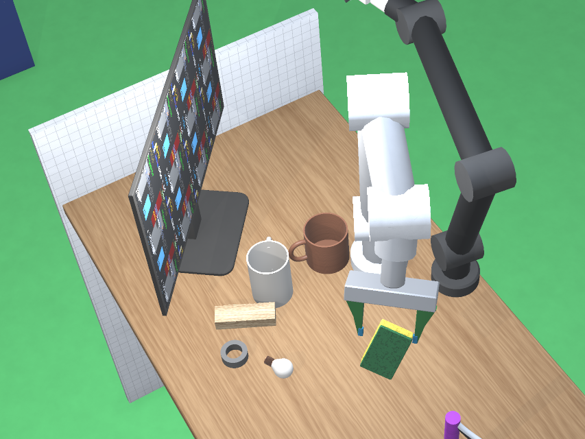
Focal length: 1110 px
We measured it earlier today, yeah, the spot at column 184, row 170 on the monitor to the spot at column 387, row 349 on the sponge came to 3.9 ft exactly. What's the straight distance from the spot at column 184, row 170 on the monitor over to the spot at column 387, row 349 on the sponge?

3.9 ft

